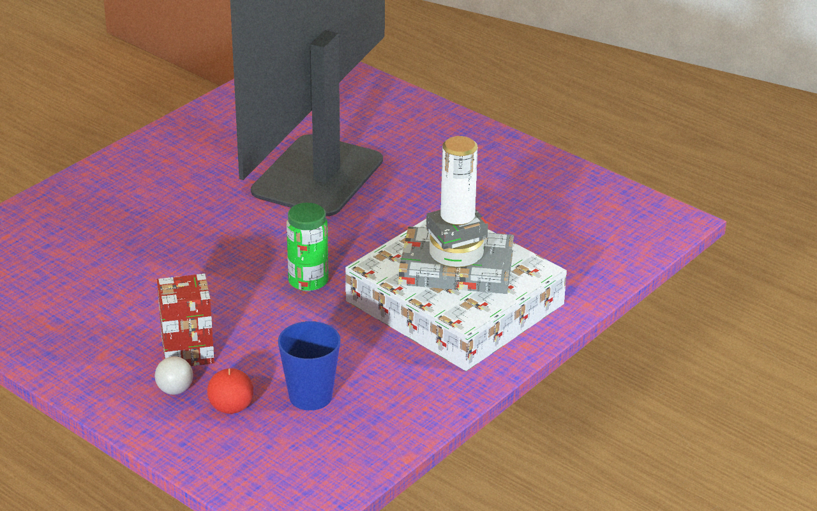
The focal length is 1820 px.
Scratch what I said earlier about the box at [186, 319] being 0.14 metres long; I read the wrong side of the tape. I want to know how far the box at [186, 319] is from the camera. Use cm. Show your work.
Real span ≈ 13.7 cm
Opposite edges: (182, 276), (189, 364)
Span in pixels = √((189 - 182)² + (364 - 276)²) = 88 px
Distance from the camera = focal length · real span / span in pixels = 1820 · 13.7 / 88 = 283.3 cm
